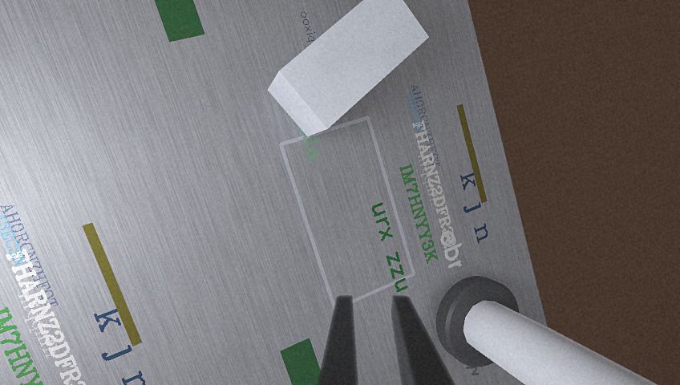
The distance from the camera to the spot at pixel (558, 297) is 157 cm.
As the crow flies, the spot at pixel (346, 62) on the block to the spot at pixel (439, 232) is 19.9 cm.
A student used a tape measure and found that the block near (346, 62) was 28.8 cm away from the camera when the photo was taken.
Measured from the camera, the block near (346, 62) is 28.8 cm away.
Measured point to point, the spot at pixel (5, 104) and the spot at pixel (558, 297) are 177.4 cm apart.
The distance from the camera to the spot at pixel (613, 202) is 163 cm.
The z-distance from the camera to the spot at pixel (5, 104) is 28.3 cm.
